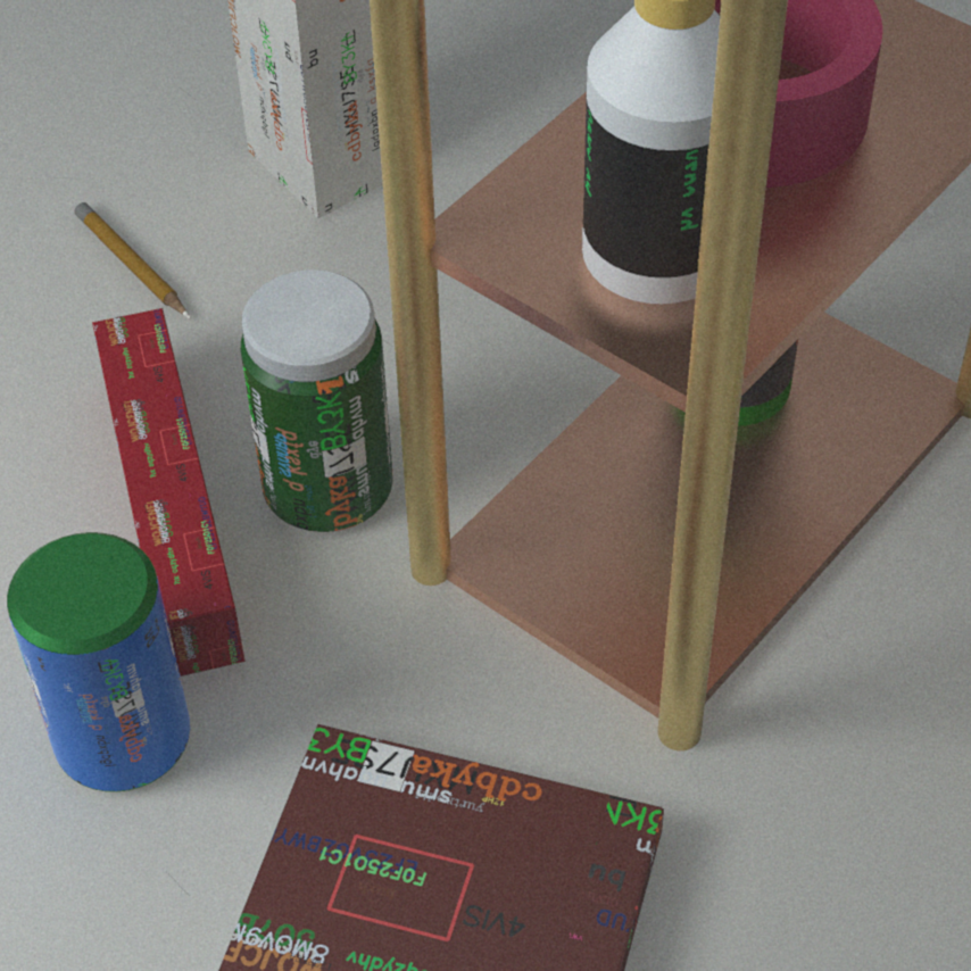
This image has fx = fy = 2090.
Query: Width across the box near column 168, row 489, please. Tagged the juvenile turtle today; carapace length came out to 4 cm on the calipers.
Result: 3.8 cm.
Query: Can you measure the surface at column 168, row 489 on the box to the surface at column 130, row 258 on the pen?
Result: 21.1 cm.
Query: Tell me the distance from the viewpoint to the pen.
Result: 120.1 cm.
